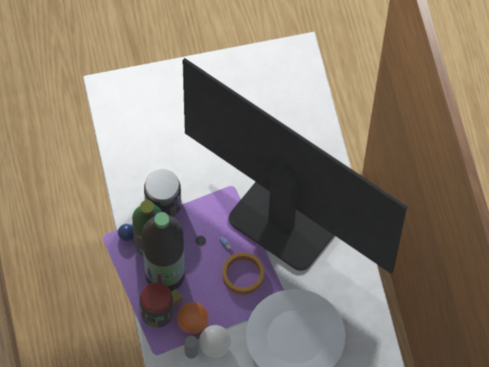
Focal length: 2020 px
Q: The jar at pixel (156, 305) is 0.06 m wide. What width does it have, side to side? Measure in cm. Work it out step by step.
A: Real span ≈ 6.0 cm (from the question)
Answer: 6.0 cm
